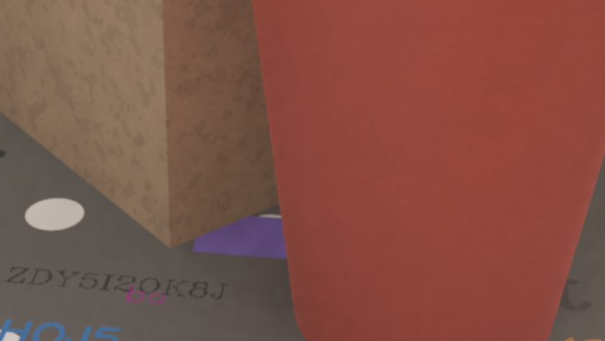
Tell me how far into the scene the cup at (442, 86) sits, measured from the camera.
20 cm.
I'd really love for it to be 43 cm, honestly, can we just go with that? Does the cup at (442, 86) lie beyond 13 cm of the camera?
Yes.
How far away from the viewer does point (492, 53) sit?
20 cm.
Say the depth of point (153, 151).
27 cm.
